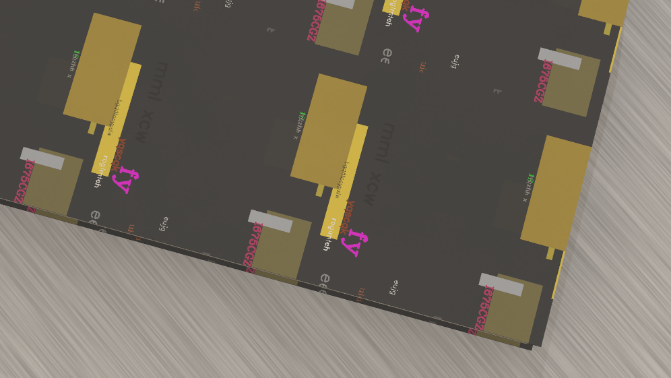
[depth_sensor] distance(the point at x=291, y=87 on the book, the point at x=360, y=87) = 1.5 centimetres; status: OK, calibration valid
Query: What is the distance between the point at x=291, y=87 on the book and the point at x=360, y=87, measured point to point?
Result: 1.5 centimetres
